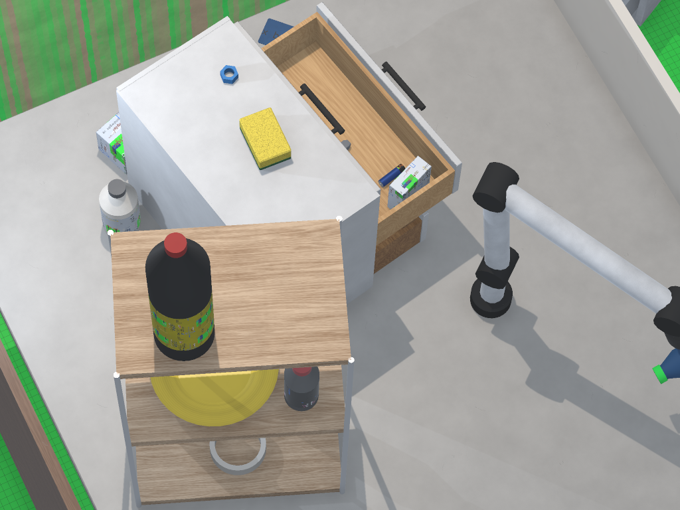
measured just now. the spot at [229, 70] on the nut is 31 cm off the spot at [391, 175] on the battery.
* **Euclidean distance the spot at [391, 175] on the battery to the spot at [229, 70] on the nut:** 31 cm
